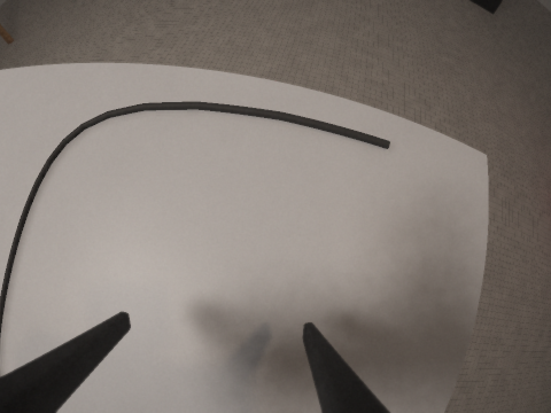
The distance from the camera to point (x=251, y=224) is 151 mm.
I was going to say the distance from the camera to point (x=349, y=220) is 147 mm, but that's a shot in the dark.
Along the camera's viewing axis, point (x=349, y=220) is 153 mm out.
